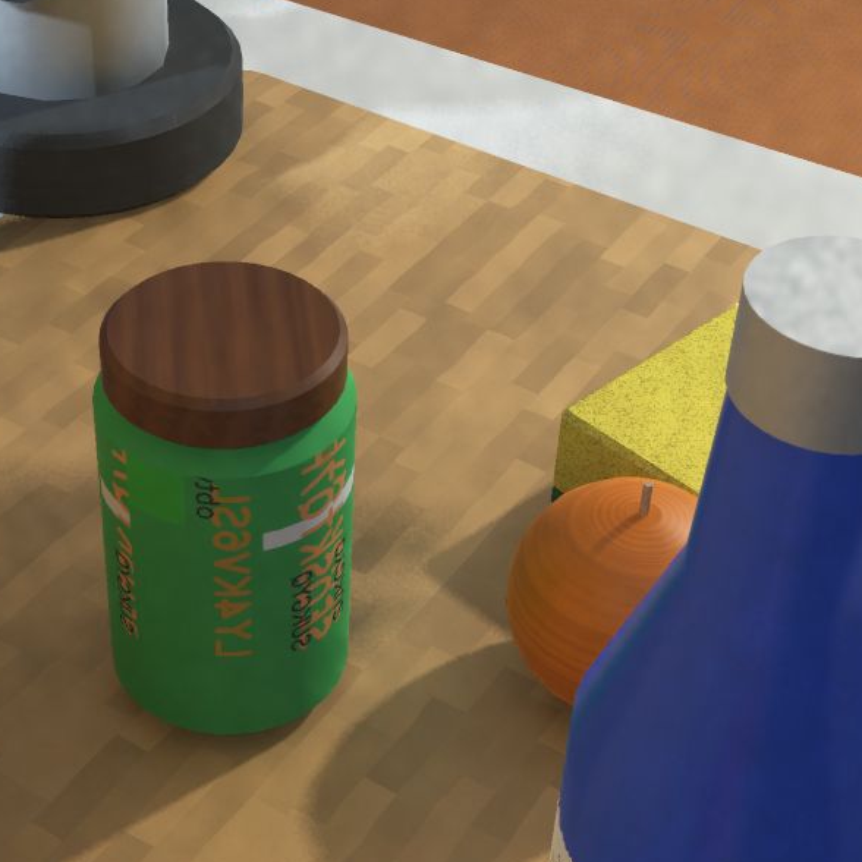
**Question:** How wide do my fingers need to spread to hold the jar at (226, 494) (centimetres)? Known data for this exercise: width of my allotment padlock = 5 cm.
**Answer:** 6.2 cm.

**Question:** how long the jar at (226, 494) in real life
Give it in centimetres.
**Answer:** 12.3 cm.

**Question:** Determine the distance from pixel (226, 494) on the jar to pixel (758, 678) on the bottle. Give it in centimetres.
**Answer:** 18 cm.

